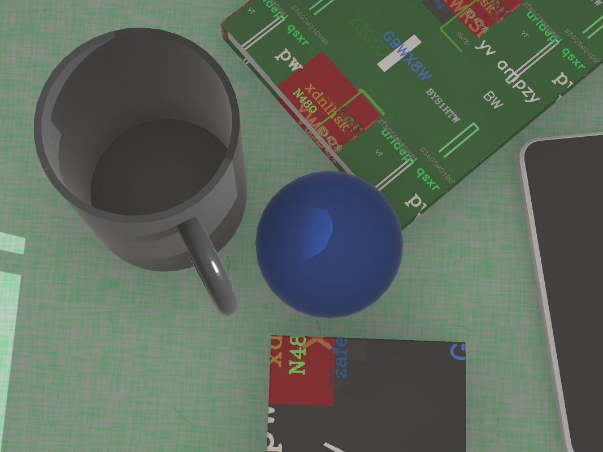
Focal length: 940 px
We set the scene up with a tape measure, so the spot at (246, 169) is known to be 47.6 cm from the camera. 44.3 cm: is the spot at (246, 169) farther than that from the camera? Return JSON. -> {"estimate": true}
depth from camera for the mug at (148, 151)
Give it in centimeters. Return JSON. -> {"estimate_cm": 47.2}
